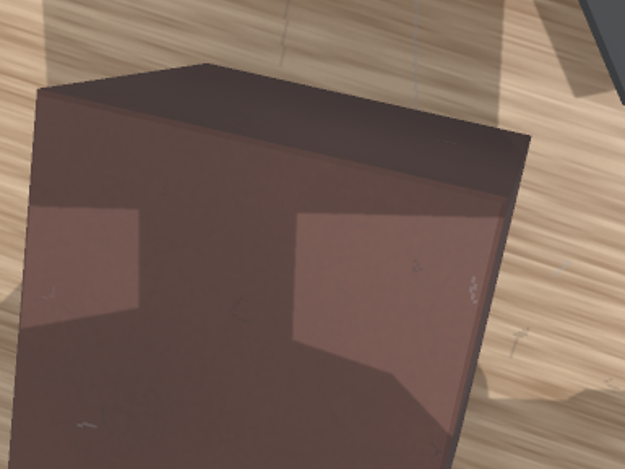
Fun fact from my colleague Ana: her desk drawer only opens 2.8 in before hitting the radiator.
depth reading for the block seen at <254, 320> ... 4 in
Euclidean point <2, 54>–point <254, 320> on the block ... 3 in
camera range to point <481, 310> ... 4 in
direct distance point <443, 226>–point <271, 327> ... 1 in
